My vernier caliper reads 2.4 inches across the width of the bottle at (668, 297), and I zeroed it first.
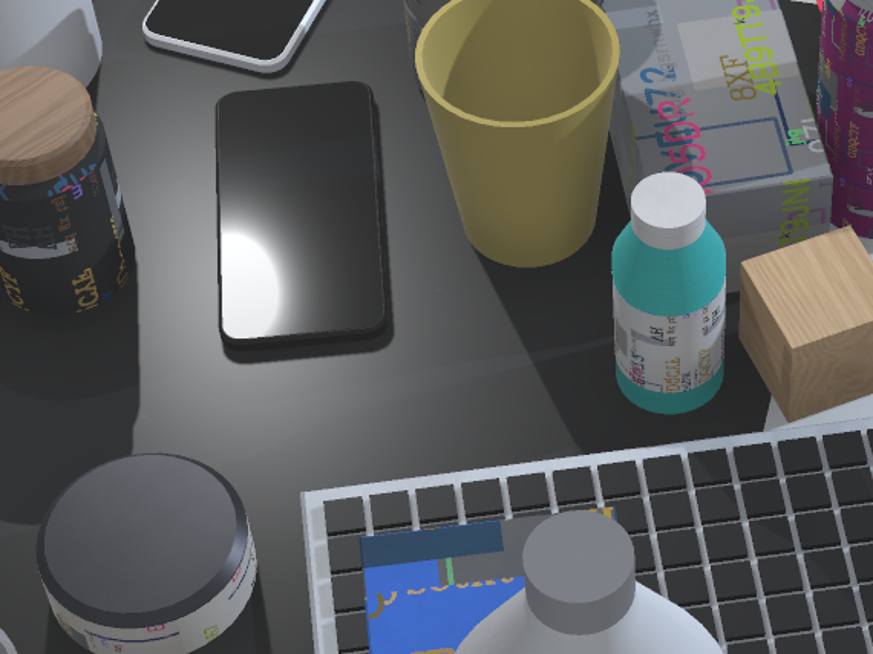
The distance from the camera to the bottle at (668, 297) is 55 inches.
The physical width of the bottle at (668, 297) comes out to 2.4 inches.
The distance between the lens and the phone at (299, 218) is 61.4 inches.
